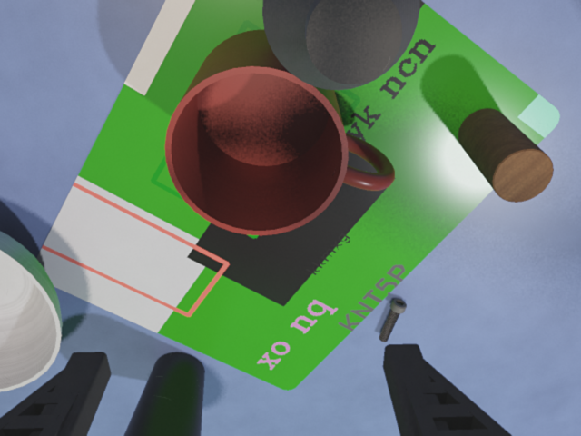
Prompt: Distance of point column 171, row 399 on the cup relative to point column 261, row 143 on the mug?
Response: 8 inches

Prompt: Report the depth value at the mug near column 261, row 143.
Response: 13 inches

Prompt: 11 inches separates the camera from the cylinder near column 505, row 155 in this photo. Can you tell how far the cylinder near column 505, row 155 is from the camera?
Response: 11 inches

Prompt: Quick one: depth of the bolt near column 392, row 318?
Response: 16 inches

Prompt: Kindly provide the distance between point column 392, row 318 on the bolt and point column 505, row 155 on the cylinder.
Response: 7 inches

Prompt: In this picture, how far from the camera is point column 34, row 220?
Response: 15 inches

